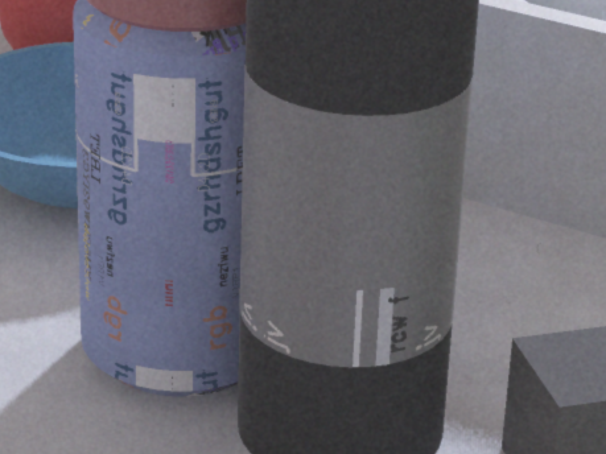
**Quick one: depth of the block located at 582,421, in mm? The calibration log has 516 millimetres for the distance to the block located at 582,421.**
516 millimetres

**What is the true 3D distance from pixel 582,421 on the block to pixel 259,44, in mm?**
roughly 133 millimetres

